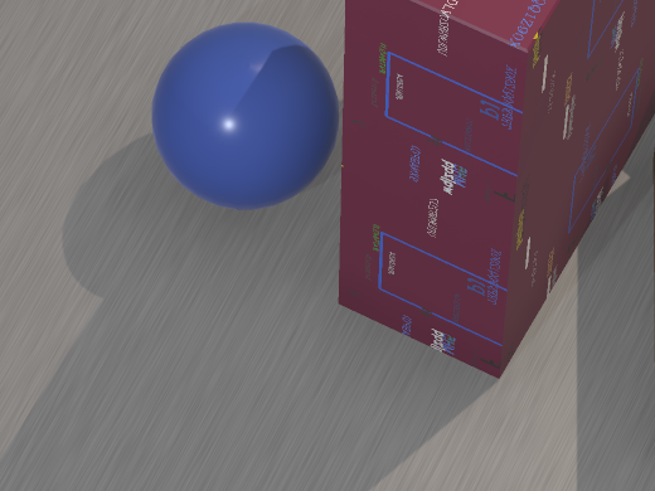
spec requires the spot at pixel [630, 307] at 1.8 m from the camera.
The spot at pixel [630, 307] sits 1.6 m from the camera.
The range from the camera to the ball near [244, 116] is 1.6 m.
